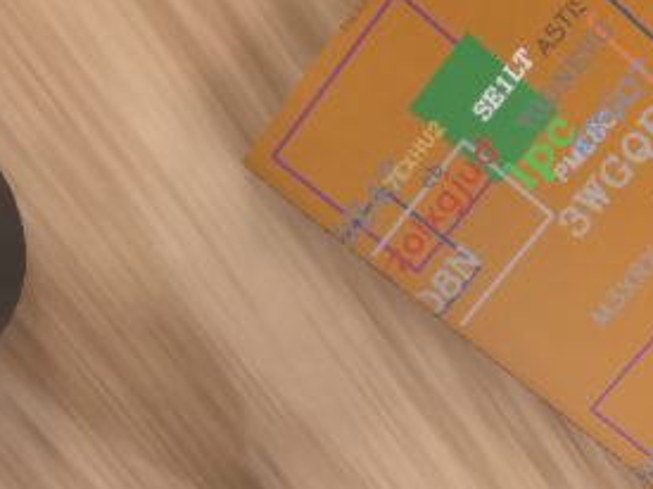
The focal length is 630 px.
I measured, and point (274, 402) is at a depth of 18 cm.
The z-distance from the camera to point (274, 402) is 18 cm.
